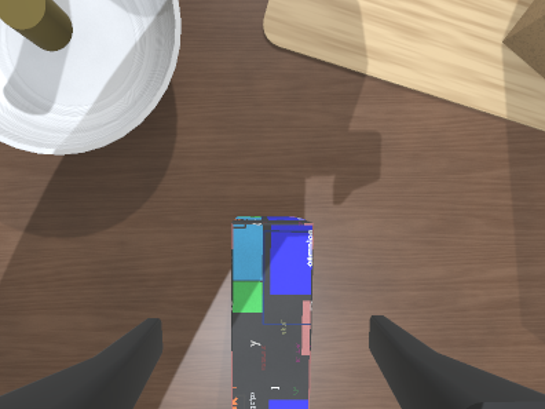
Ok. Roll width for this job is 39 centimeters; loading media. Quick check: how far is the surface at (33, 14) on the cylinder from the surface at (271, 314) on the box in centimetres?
19.2 centimeters
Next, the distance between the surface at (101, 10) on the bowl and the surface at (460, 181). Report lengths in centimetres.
24 centimeters
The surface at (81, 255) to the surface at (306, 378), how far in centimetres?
16 centimeters
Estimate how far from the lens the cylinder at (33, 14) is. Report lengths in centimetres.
21.9 centimeters
